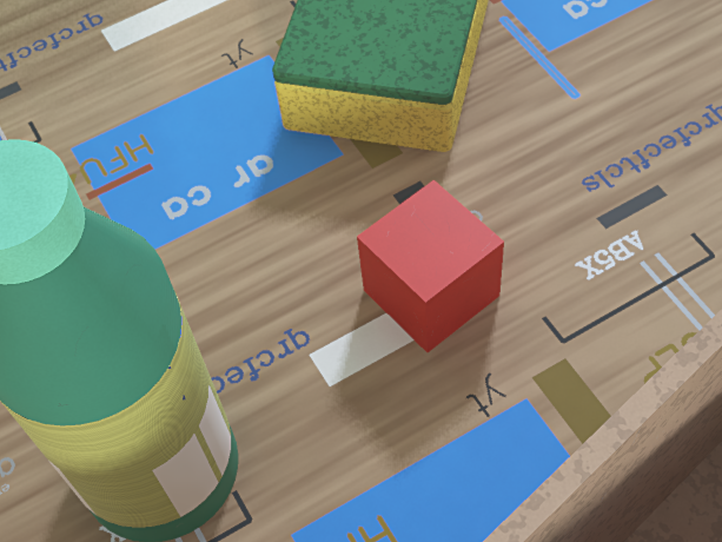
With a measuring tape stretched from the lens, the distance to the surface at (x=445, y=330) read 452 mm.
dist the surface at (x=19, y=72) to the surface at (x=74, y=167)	74 mm.
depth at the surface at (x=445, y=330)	452 mm.
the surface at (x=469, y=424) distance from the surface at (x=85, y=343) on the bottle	184 mm.
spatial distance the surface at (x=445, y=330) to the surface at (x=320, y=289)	60 mm.
